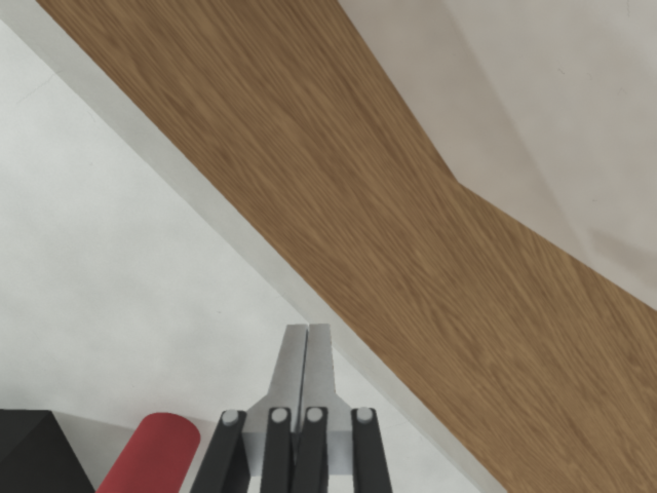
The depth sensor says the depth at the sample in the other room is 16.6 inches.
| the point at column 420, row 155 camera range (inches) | 30.6 |
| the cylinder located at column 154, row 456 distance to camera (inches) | 6.9 |
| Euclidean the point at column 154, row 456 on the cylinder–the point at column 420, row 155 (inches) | 30.2 |
